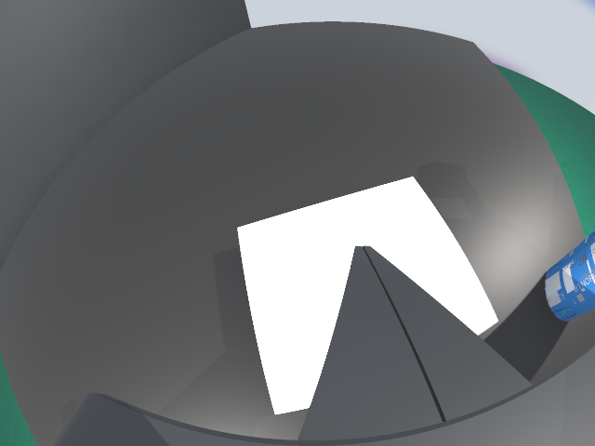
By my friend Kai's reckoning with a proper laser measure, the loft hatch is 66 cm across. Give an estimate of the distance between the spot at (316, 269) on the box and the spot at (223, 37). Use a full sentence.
The direct distance between the spot at (316, 269) on the box and the spot at (223, 37) works out to 100.2 cm.
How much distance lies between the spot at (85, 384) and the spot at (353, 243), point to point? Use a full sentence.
The direct distance between the spot at (85, 384) and the spot at (353, 243) works out to 27.4 cm.
